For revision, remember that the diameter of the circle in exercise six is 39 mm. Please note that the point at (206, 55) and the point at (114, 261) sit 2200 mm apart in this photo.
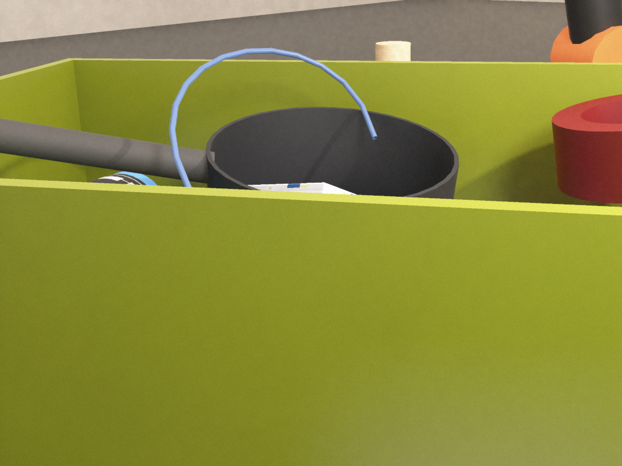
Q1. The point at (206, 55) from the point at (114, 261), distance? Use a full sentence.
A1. As the crow flies, the point at (206, 55) to the point at (114, 261) is 2200 mm.

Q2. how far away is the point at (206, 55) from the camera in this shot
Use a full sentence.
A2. Along the camera's viewing axis, the point at (206, 55) is 2484 mm out.

